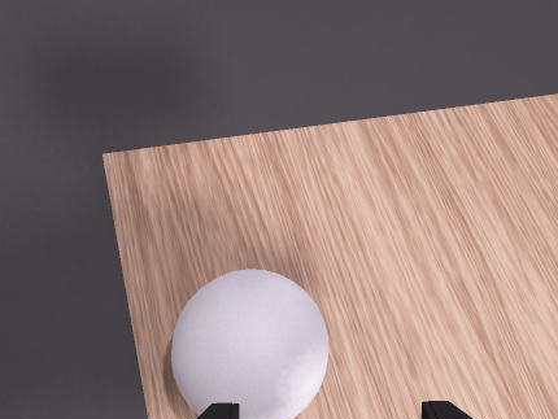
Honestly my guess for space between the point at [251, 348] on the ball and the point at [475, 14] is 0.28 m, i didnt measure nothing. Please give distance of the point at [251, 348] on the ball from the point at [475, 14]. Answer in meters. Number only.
0.291
